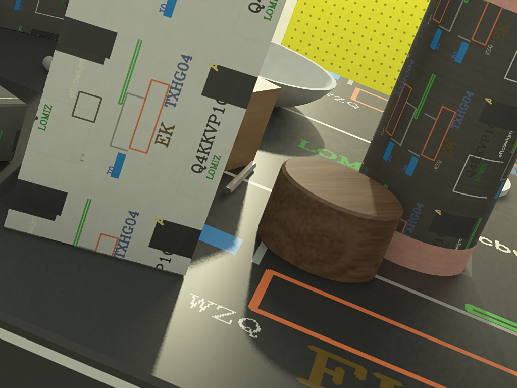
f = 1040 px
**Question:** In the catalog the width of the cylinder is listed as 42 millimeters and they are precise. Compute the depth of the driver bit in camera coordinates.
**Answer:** roughly 383 millimeters

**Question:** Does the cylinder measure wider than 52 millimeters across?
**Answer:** no

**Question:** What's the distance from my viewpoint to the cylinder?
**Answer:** roughly 327 millimeters

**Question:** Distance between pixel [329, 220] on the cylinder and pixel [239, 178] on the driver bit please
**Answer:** roughly 65 millimeters

